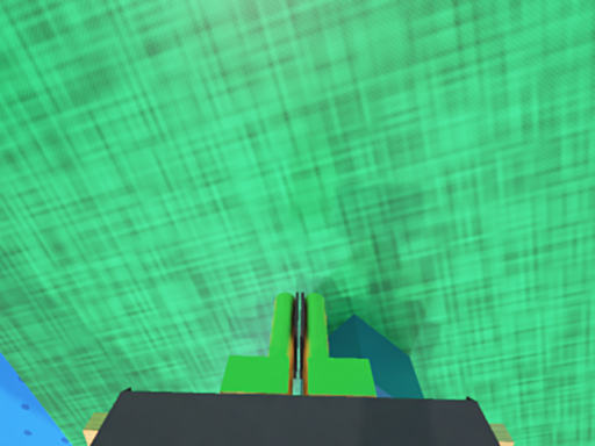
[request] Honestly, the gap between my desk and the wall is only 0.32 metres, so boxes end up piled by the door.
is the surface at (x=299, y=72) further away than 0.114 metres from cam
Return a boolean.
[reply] True
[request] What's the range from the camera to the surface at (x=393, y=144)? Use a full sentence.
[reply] The surface at (x=393, y=144) is at a depth of 0.148 metres.
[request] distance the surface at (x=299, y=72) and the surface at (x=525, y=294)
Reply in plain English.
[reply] Straight-line distance, the surface at (x=299, y=72) to the surface at (x=525, y=294): 0.155 metres.
